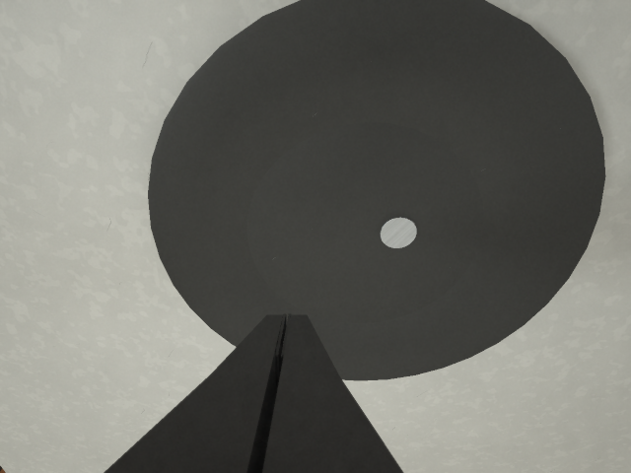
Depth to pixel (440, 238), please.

about 186 mm

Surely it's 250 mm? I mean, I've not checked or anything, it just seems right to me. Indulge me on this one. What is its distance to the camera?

about 186 mm

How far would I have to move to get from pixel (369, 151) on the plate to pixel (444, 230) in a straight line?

about 67 mm

